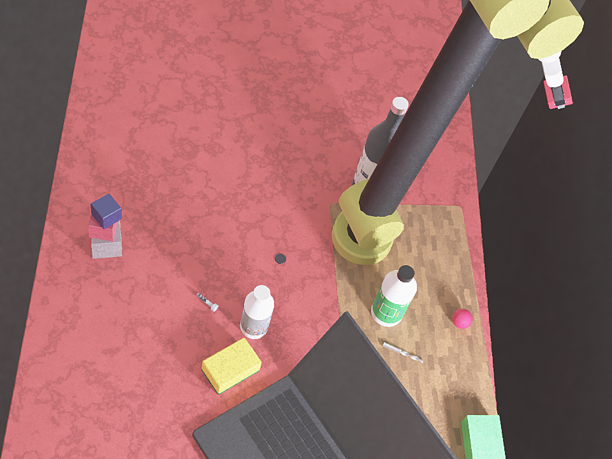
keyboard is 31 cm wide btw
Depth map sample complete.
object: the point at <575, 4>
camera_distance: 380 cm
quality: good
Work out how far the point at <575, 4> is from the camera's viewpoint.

380 cm

